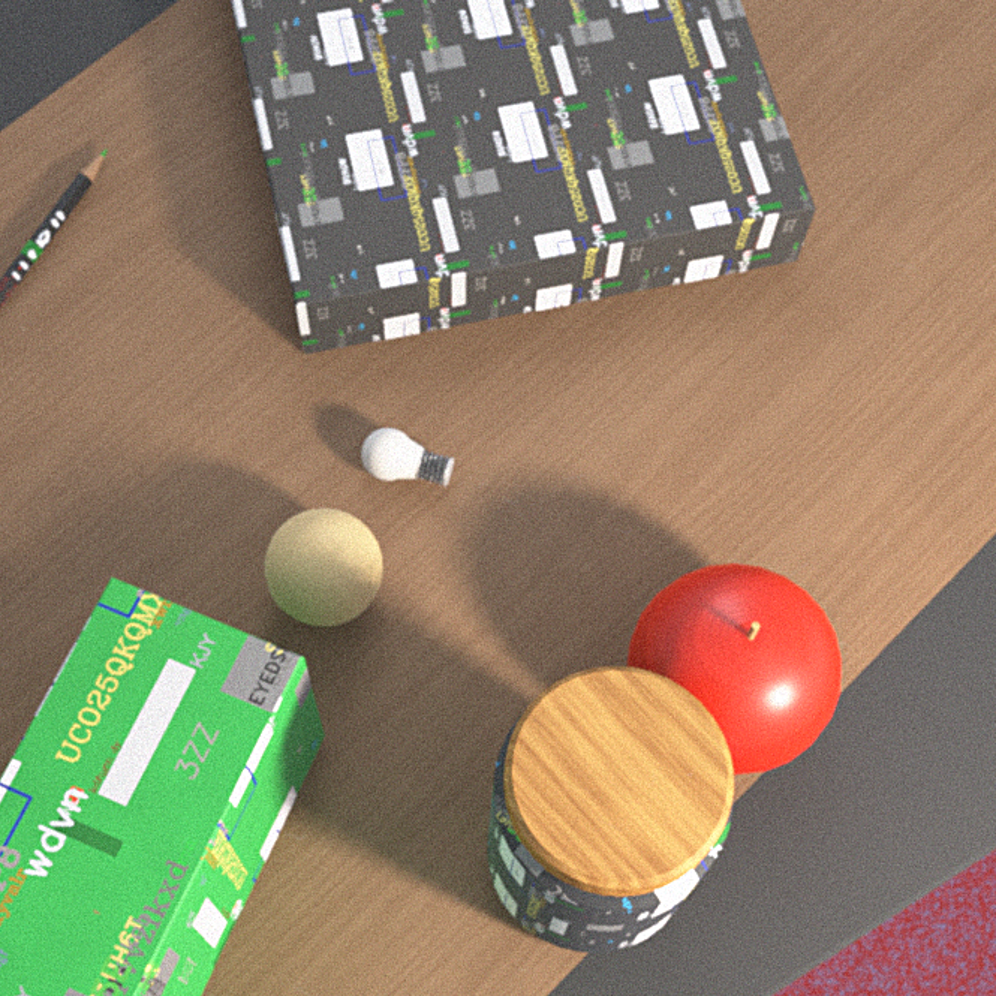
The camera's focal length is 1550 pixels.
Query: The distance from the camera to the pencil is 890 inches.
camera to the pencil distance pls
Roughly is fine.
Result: 890 inches can't be right. It looks like about 25 inches.
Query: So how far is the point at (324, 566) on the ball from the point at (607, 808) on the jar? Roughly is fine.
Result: Looks like 6 inches.
